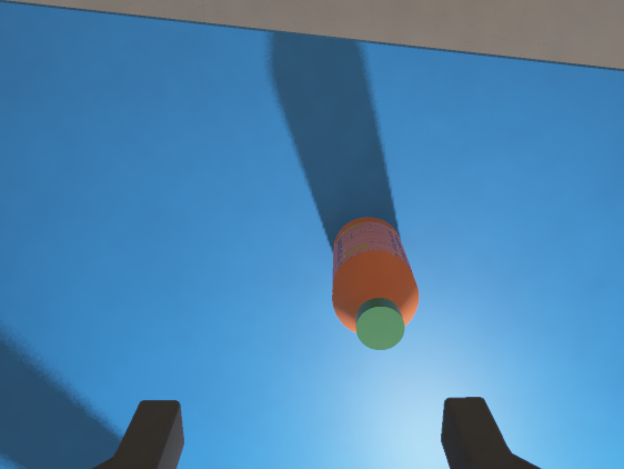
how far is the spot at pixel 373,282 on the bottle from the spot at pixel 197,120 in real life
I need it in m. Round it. 0.21
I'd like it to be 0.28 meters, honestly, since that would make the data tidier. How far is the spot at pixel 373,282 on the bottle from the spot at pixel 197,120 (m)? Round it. 0.21
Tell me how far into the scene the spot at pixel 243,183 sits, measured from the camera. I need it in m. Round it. 0.45
